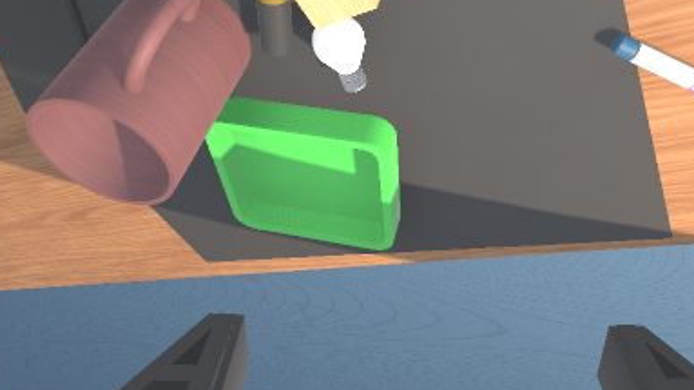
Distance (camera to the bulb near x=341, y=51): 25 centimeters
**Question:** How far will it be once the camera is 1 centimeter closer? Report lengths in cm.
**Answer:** Going by the figure you gave, it's 24 centimeters.

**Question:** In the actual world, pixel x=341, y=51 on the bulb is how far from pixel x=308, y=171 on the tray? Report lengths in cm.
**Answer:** It comes to 10.9 centimeters.

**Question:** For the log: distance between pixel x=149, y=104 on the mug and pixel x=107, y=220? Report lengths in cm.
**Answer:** 25.4 centimeters

